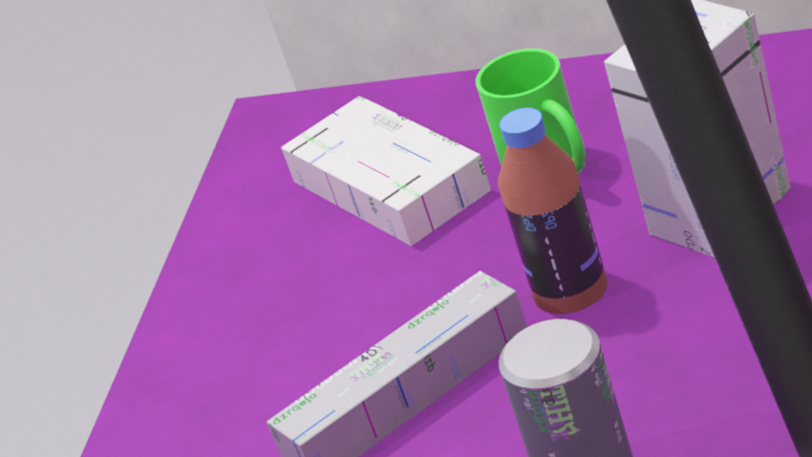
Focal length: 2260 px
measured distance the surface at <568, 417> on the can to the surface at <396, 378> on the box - 0.2 meters.
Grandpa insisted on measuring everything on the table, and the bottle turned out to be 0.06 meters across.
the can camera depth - 1.53 meters.
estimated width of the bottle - 0.06 meters.
